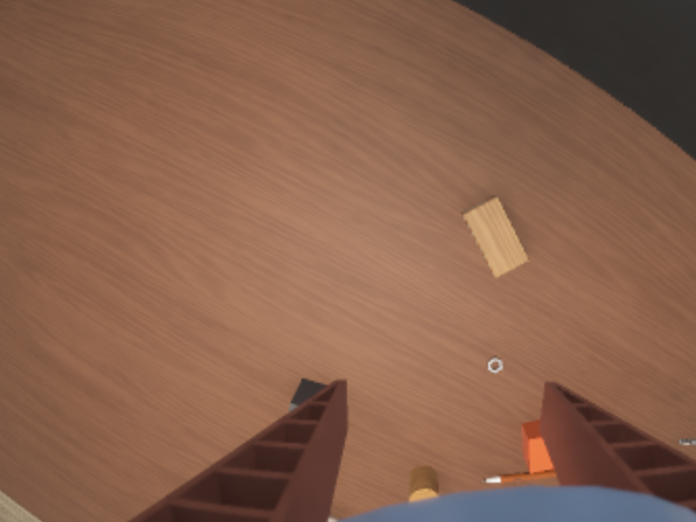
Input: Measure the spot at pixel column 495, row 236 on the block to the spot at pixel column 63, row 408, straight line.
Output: approx. 0.51 metres
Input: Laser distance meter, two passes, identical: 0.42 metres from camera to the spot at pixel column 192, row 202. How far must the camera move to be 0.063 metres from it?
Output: 0.357 metres
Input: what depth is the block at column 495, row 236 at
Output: approx. 0.377 metres
